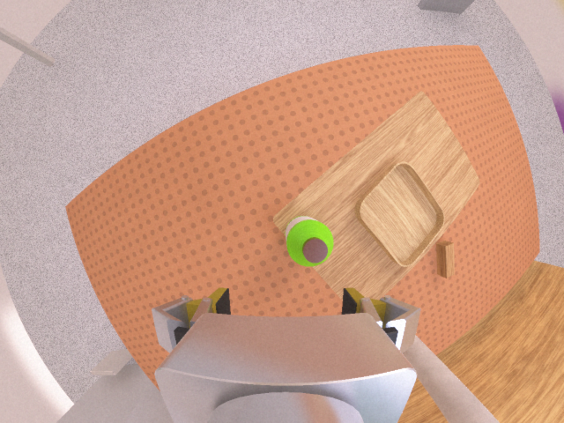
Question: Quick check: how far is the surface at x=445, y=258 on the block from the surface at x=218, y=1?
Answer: approximately 214.6 cm

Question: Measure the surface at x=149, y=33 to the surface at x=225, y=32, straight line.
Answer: approximately 71 cm

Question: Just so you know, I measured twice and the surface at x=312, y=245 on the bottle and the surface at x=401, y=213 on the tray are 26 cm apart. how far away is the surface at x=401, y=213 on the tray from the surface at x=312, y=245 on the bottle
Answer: 26 cm

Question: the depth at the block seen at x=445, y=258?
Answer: approximately 38.6 cm

